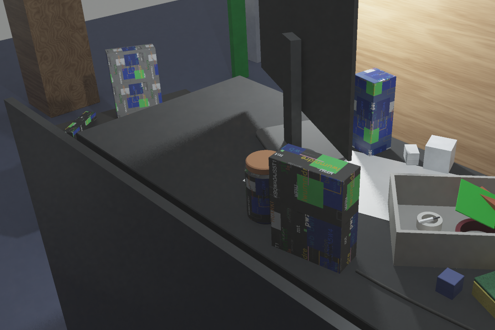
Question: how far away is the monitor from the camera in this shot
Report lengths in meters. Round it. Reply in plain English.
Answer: It's about 1.28 m away.

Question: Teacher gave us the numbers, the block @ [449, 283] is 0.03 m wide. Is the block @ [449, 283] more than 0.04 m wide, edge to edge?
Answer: no

